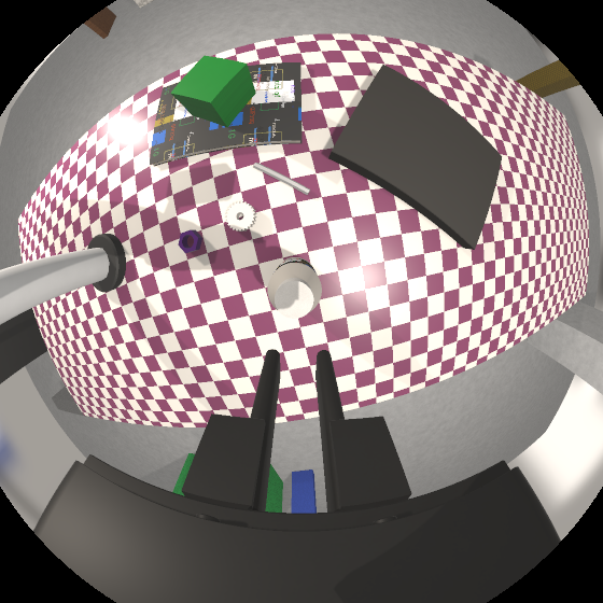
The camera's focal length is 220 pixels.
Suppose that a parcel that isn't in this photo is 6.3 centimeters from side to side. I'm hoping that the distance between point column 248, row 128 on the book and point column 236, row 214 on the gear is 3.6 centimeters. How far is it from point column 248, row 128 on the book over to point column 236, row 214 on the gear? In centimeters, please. 11.1 centimeters
